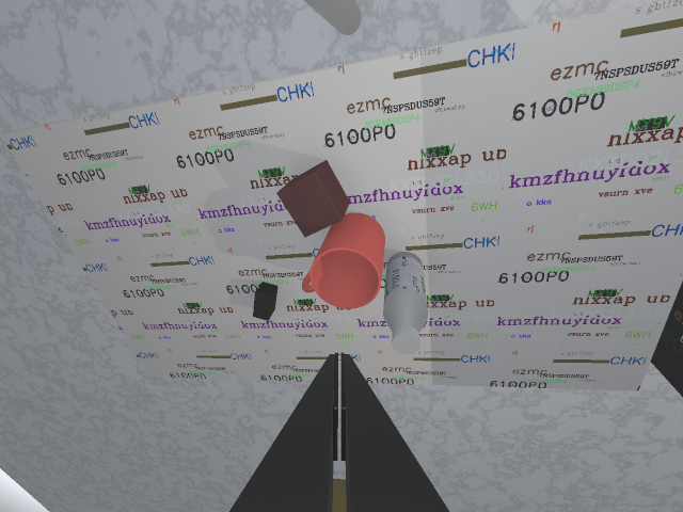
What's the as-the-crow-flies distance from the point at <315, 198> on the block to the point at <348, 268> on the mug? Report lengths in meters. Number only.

0.137

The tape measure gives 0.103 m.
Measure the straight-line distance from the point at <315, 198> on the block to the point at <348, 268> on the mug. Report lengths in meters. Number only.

0.103

